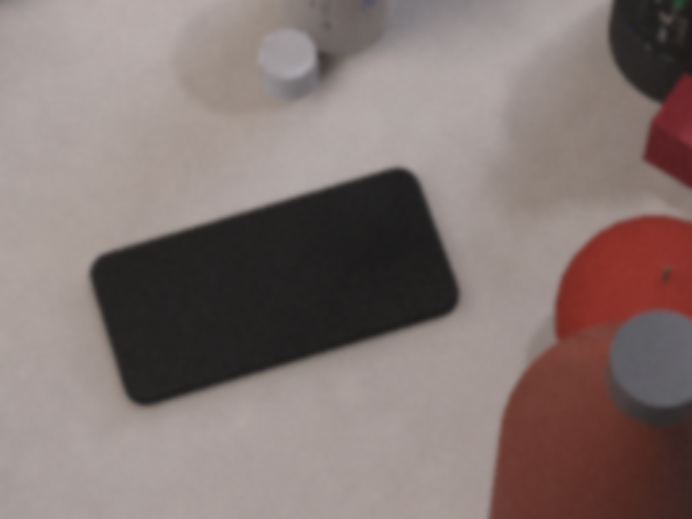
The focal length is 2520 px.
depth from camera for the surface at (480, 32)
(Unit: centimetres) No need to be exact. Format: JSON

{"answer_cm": 113}

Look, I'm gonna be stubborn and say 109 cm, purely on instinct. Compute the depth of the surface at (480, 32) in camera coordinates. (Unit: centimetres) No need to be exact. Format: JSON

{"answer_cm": 113}

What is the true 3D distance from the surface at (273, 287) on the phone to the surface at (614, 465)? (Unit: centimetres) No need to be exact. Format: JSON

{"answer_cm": 34}

